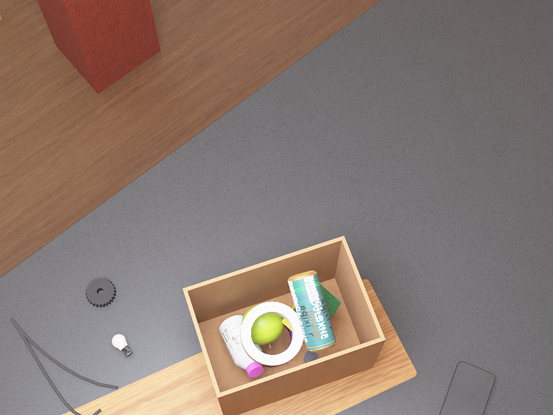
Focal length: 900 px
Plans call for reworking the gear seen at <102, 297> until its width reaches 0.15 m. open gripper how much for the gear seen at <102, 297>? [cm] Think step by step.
Distance from the camera ≈ 177.2 cm
Edges: (88, 300), (113, 284)
Size in the image = √((113 - 88)² + (300 - 284)²) = 30 px
True size = distance from the camera × size in the image / focal length = 177.2 × 30 / 900 = 5.9 cm
